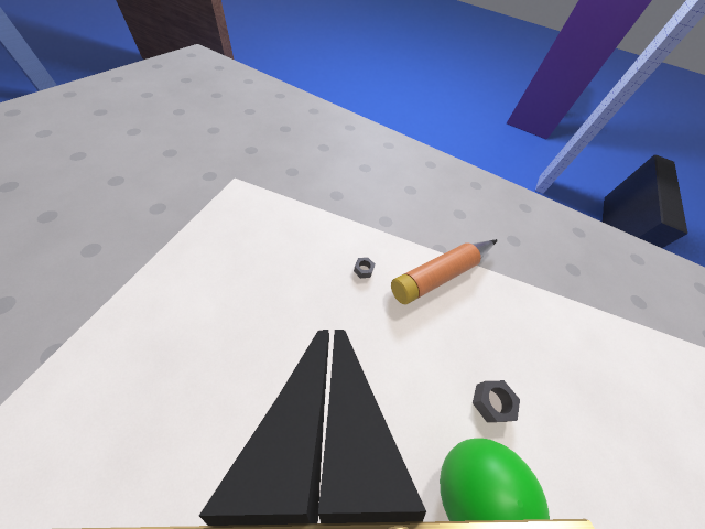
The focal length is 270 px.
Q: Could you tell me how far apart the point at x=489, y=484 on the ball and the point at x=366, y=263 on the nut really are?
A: That's roughly 129mm.
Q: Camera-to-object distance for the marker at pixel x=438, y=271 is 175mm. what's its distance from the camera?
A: According to the information above, 175mm.
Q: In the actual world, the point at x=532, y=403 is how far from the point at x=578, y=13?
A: It comes to 1876mm.
